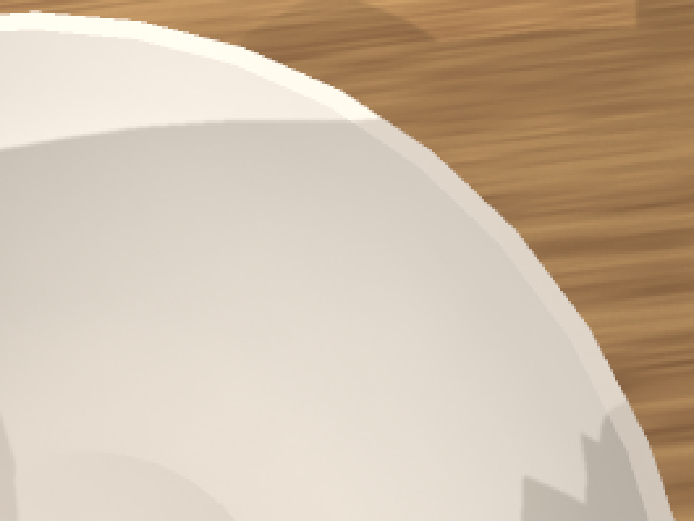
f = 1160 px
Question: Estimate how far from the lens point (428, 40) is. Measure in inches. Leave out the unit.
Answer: 9.4

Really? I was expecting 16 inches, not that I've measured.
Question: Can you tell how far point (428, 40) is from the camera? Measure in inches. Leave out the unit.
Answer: 9.4

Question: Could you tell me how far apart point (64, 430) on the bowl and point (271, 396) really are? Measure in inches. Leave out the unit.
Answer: 1.5

